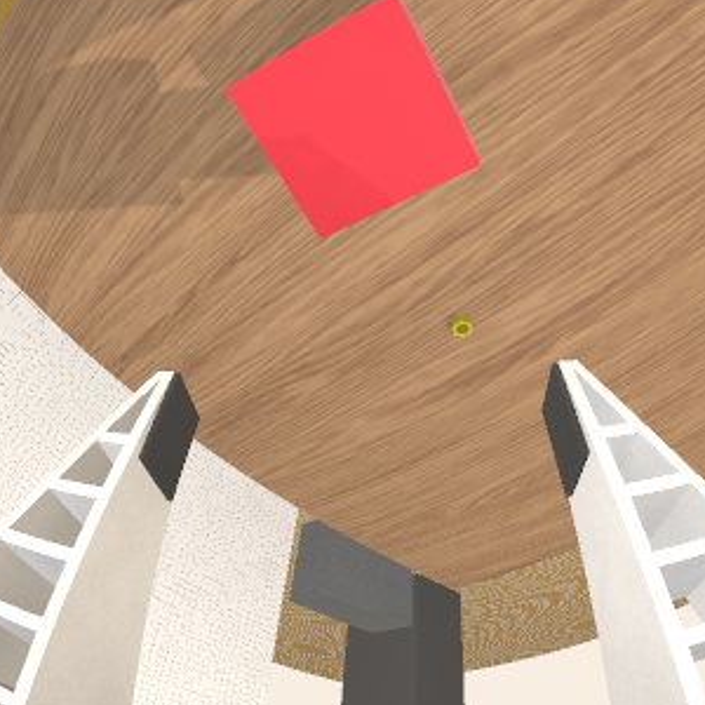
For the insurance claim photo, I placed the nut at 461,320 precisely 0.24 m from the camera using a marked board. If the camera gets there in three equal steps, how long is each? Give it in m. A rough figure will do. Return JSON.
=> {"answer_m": 0.08}
